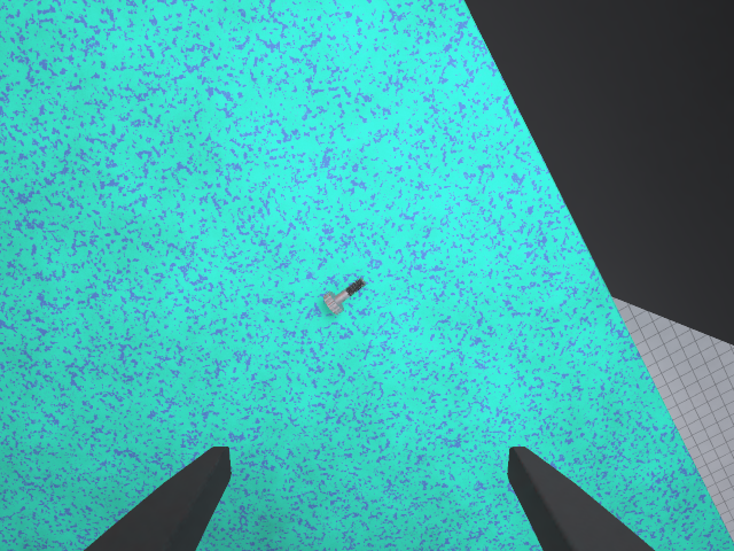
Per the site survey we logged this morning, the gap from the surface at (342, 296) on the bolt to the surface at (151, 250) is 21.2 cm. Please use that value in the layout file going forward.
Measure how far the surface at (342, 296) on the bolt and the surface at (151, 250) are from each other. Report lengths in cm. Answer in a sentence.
From the surface at (342, 296) on the bolt to the surface at (151, 250) it is 21.2 centimeters.

